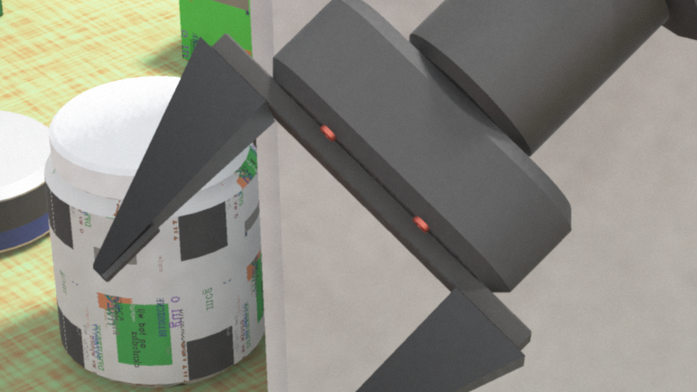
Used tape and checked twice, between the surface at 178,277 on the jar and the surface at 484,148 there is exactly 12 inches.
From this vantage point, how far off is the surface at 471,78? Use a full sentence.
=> The surface at 471,78 has a depth from the camera of 19.8 inches.
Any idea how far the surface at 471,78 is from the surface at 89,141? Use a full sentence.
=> A string stretched from the surface at 471,78 to the surface at 89,141 would measure 12.3 inches.
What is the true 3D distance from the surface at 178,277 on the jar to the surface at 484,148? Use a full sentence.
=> The surface at 178,277 on the jar and the surface at 484,148 are 12 inches apart.
